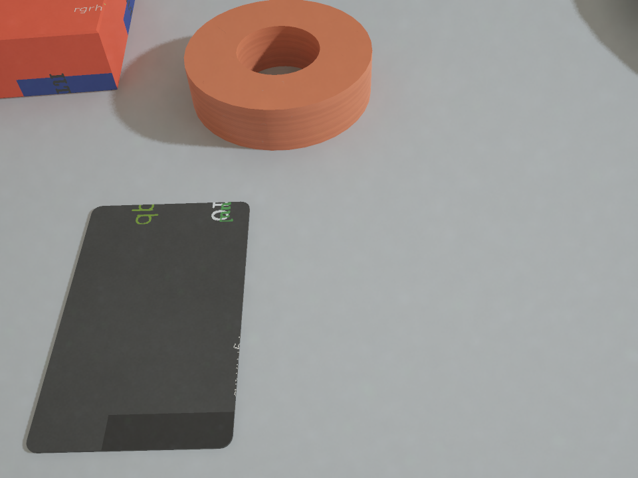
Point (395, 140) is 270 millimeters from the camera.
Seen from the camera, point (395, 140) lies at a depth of 270 millimeters.
